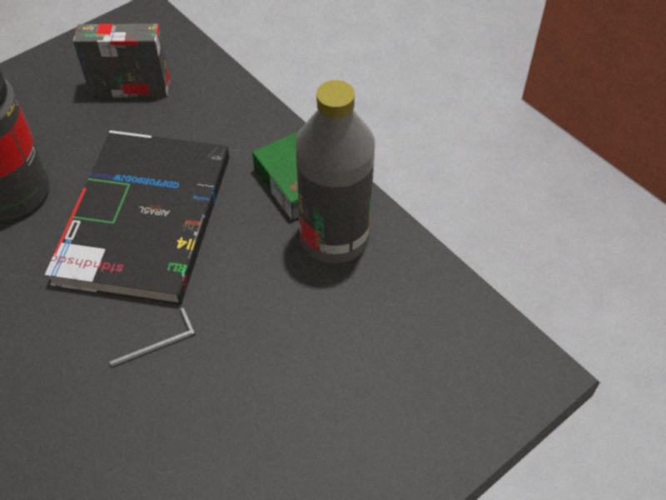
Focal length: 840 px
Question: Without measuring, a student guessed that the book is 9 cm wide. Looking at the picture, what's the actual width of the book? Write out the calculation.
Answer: Depth ~ 79.5 cm
Endpoints: (80, 196), (203, 237)
Apparent size = sqrt((203 - 80)**2 + (237 - 196)**2) = 130 px
Physical size = depth * apparent size / focal length = 79.5 * 130 / 840 = 12.3 cm
